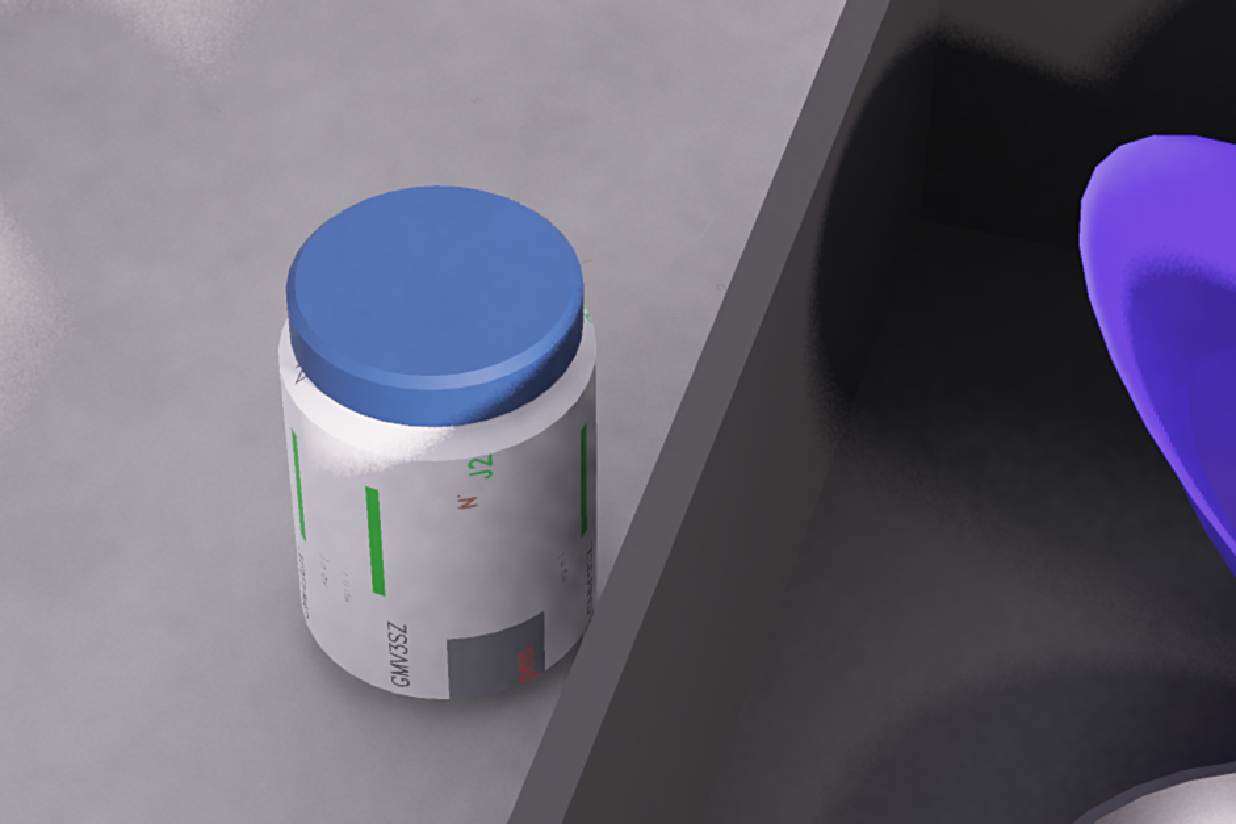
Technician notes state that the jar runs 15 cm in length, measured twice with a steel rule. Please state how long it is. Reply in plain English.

It's 15 cm.

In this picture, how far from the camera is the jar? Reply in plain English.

The camera is 95.3 cm from the jar.

